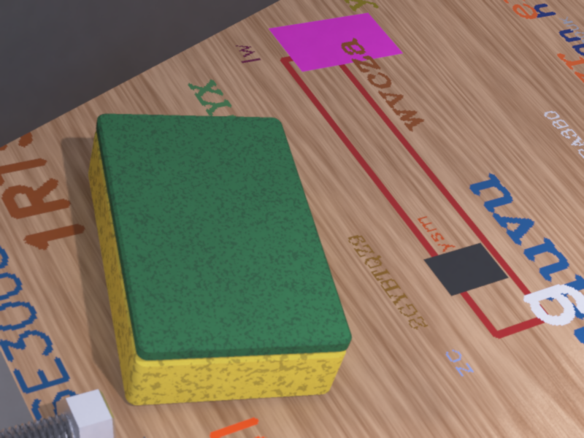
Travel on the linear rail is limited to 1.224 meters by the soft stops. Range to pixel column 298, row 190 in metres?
0.412 meters
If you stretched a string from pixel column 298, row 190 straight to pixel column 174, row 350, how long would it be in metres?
0.086 meters
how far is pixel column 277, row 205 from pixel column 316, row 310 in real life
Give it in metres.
0.046 meters
